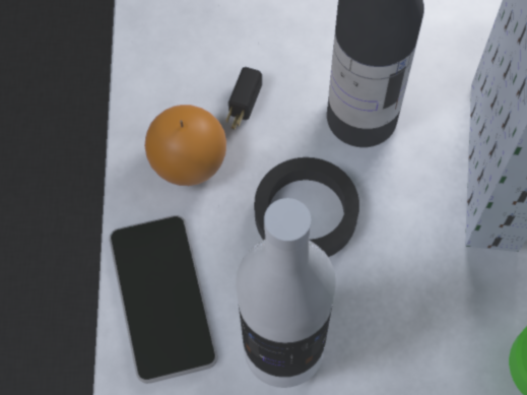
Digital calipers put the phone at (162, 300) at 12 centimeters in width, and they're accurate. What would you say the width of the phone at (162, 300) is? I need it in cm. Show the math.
Real size ~ 12.0 cm (as stated)
There's nothing to calculate: the width is 12.0 cm.
